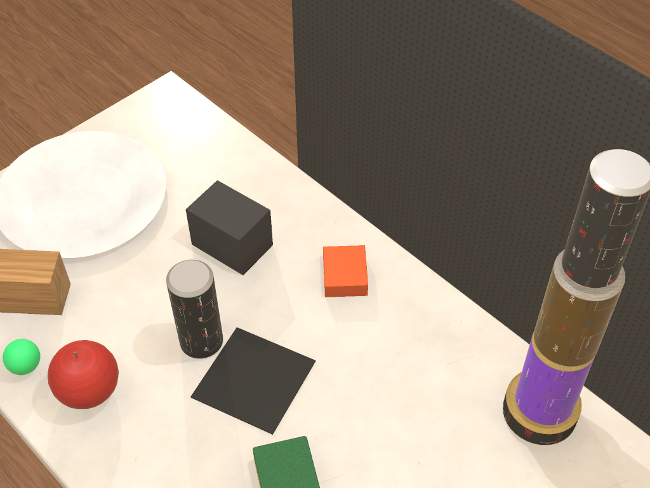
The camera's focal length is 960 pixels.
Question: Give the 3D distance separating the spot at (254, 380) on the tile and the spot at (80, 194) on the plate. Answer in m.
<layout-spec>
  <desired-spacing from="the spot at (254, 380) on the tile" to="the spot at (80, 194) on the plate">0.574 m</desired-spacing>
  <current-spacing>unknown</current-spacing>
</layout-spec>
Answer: 0.39 m

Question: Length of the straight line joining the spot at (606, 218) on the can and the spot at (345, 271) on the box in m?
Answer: 0.466 m

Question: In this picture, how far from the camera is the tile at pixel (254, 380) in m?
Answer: 1.14 m

